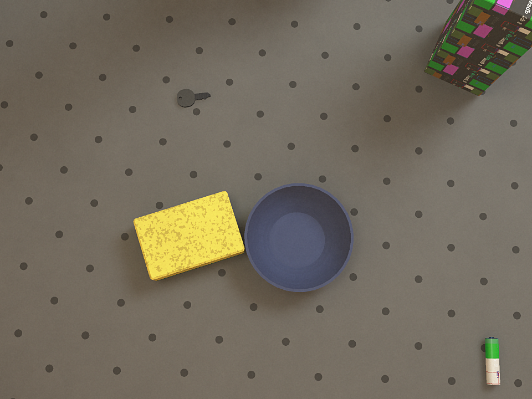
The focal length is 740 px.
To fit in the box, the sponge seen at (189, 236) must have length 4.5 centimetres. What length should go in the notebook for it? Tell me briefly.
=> close to 10.5 centimetres
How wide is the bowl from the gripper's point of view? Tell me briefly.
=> Approximately 11.8 centimetres.
